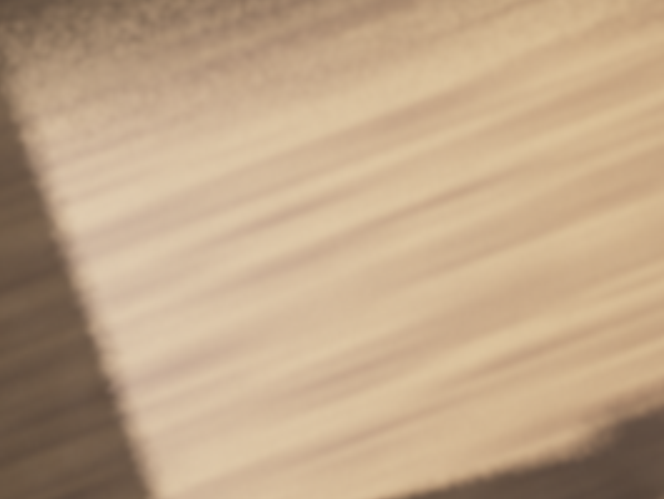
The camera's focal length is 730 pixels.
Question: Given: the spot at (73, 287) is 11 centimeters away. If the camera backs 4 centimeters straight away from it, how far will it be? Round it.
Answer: It works out to 15 centimeters.

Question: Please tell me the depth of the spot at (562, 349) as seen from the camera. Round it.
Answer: That's 10 centimeters.

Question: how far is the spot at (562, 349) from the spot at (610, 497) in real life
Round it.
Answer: It comes to 2 centimeters.

